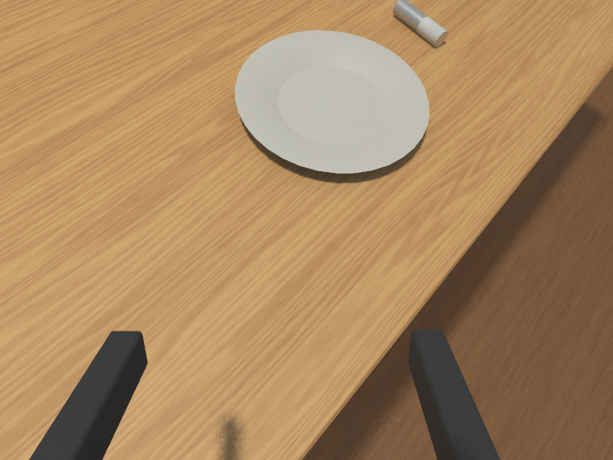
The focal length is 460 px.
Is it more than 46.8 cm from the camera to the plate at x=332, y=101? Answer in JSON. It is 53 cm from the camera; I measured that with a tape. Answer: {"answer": true}
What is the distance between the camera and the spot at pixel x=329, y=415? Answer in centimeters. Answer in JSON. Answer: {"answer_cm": 36.5}
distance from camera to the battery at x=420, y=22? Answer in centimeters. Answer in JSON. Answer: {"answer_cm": 59.8}
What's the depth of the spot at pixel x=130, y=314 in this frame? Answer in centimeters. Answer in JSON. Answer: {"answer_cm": 38.9}
